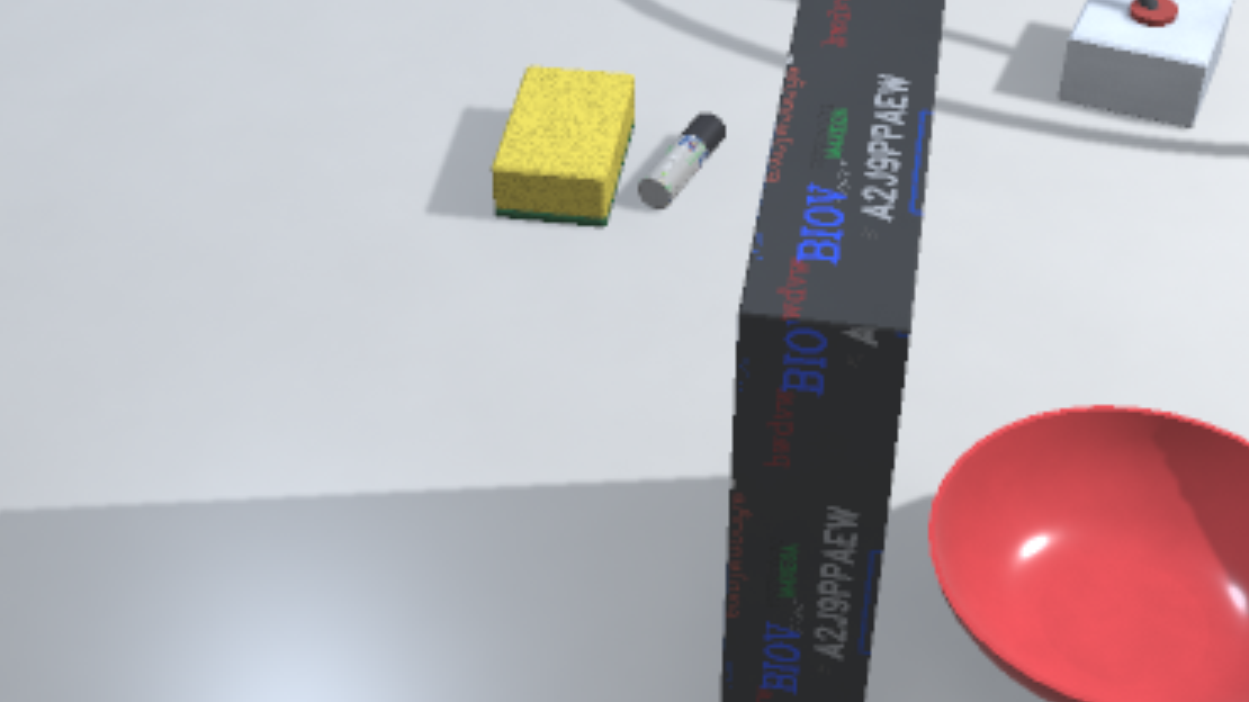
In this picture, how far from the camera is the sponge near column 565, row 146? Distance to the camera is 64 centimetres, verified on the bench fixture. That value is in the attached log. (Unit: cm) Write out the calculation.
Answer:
Distance from the camera = 64.0 cm (from the question)
So the depth is 64.0 cm.
